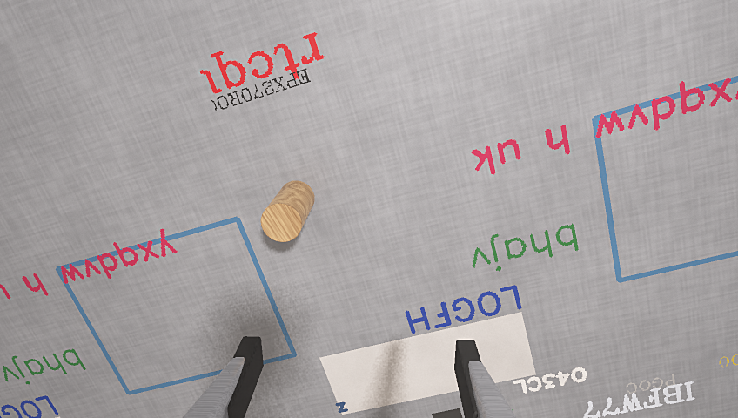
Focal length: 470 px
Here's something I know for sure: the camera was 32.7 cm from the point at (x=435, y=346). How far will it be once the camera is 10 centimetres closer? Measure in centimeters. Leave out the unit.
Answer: 22.7
